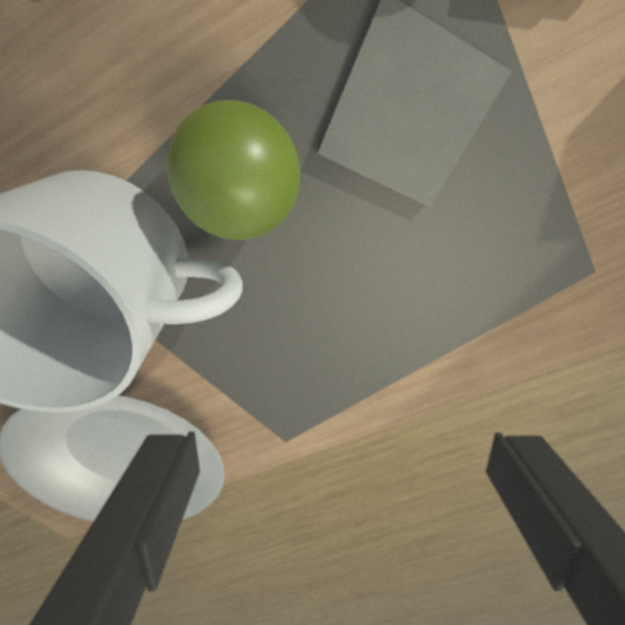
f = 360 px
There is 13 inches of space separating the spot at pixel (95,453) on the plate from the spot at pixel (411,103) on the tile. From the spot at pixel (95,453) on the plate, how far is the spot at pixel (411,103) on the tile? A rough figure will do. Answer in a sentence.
It comes to 13 inches.
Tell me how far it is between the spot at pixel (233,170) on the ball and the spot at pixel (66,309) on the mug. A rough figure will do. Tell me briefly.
Straight line: 6 inches.
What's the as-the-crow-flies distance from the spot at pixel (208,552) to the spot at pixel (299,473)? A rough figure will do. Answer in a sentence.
It comes to 35 inches.
